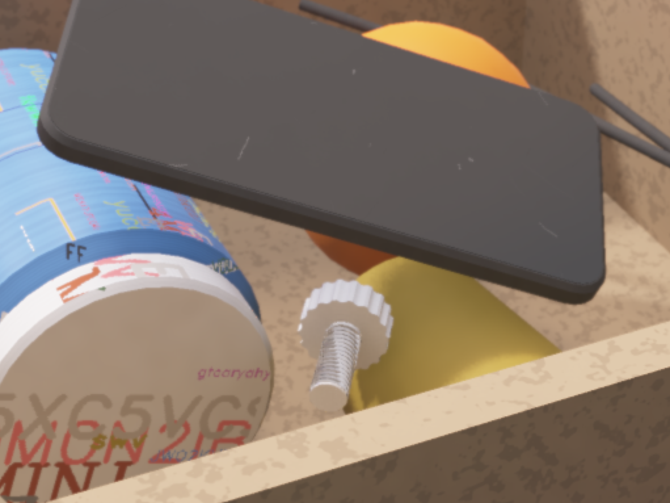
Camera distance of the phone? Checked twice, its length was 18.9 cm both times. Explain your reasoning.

Actual span ≈ 18.9 cm, as given
Opposite edges: (57, 49), (603, 211)
Apparent span = √((603 − 57)² + (211 − 49)²) = 570 px
Focal length ≈ 1660 px
Distance = focal length × actual span ÷ apparent span = 1660 × 18.9 ÷ 570 = 55.0 cm
